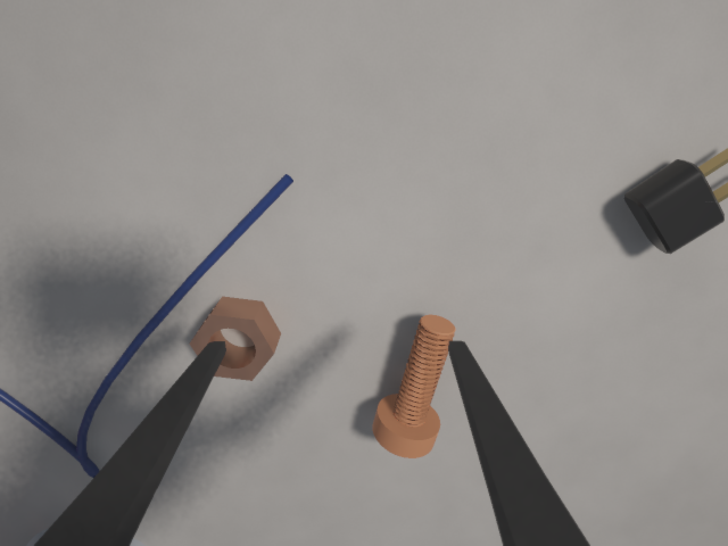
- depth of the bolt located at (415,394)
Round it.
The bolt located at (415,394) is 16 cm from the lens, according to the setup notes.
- It's 16 cm.
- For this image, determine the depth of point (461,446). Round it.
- The depth is 19 cm.
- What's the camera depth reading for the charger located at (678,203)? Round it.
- That's 13 cm.
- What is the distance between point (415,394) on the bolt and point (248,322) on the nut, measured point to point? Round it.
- 6 cm
